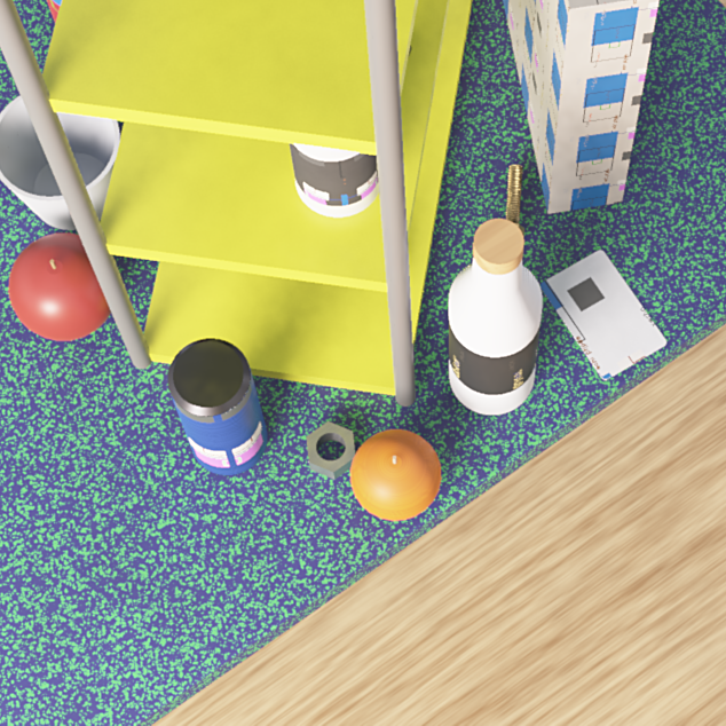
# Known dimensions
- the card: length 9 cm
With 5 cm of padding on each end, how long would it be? 19 cm
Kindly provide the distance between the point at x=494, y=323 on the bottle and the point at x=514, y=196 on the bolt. 23 cm
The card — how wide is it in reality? 6 cm
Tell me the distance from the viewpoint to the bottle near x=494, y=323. 133 cm
